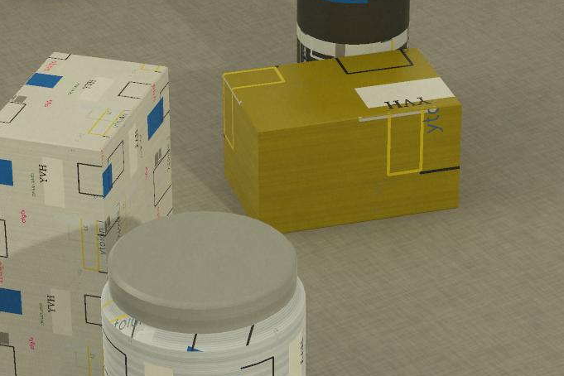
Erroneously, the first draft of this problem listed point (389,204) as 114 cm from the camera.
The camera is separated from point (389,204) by 131 cm.
